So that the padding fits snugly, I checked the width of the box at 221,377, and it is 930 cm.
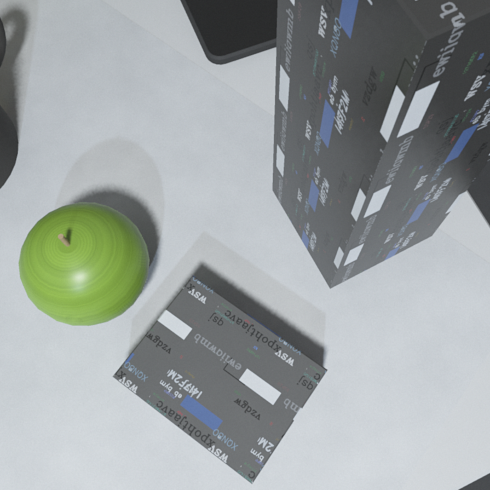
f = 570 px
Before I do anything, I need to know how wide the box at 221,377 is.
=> I think there's been a mix-up: it looks like 8.5 cm, not 930 cm.
